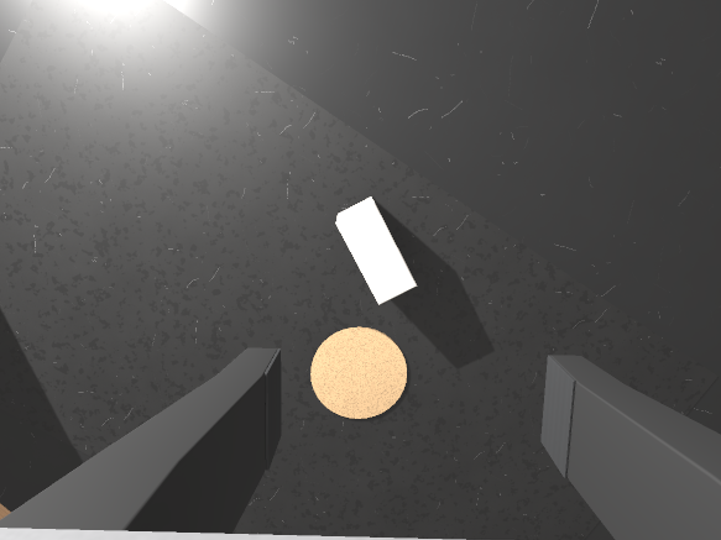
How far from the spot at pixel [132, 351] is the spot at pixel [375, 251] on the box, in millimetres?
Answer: 248mm.
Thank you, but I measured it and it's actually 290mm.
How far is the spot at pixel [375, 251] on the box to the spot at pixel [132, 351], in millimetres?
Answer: 290mm.
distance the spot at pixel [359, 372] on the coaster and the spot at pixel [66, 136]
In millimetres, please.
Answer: 372mm.
